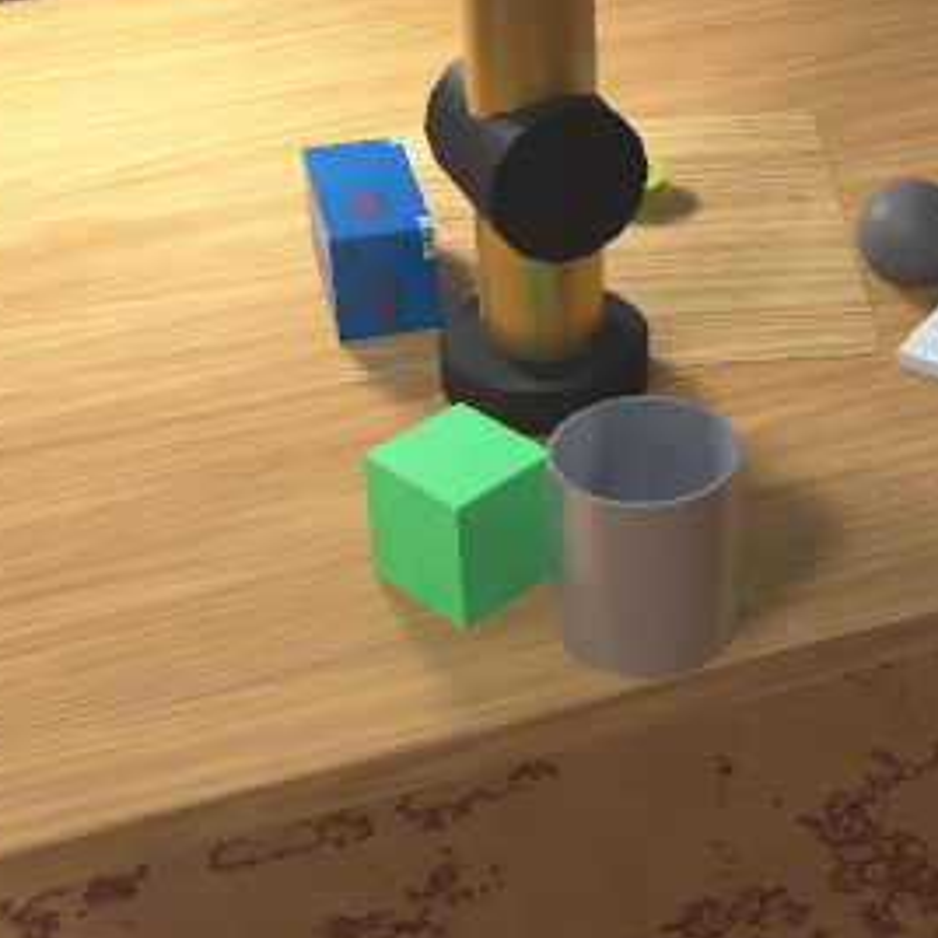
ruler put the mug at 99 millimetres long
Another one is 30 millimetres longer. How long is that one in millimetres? It works out to 129 millimetres.
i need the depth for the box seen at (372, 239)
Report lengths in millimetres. The box seen at (372, 239) sits 959 millimetres from the camera.
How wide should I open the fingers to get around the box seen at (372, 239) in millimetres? The width of the box seen at (372, 239) is 51 millimetres.
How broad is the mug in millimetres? For the mug, the width is 65 millimetres.
